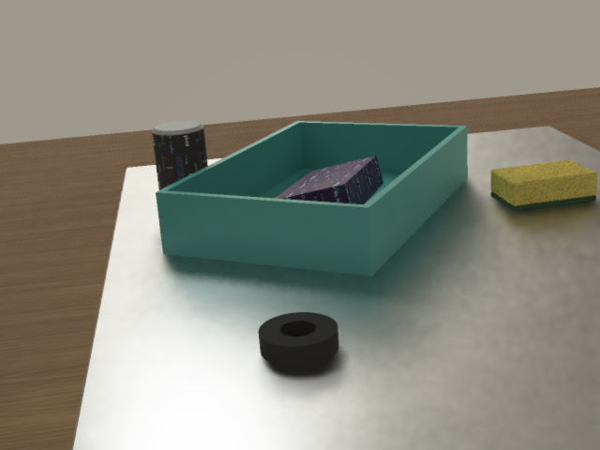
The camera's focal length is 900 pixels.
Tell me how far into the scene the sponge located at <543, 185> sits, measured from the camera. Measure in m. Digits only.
1.102

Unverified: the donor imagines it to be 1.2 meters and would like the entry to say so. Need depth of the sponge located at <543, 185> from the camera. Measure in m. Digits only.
1.102

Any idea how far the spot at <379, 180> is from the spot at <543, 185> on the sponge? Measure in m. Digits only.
0.202

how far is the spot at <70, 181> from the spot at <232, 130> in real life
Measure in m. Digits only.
1.239

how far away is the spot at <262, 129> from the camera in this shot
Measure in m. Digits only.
5.499

